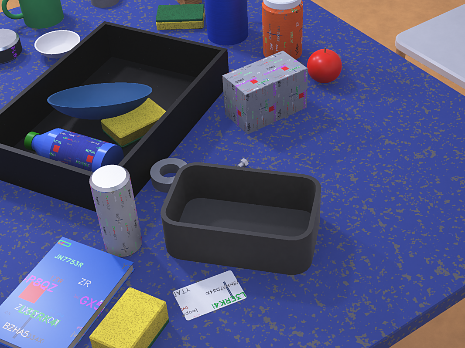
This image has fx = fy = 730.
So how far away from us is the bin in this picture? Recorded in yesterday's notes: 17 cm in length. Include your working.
Physical size: about 17.0 cm (from the question)
Edges: (162, 206), (318, 227)
Apparent size = sqrt((318 - 162)^2 + (227 - 206)^2) = 157 px
Depth = focal length * physical size / apparent size = 730 * 17.0 / 157 = 79.0 cm
